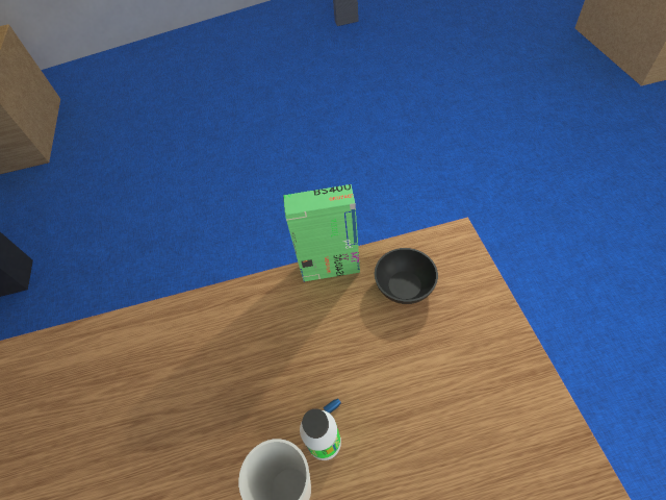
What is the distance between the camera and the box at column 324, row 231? 63.6 centimeters, roughly.
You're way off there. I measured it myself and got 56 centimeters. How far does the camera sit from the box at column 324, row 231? That's 56 centimeters.
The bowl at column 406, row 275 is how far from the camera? 63.7 centimeters.
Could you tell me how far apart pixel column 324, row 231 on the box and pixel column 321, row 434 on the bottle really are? It comes to 24 centimeters.
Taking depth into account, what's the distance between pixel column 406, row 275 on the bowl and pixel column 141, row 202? 128.8 centimeters
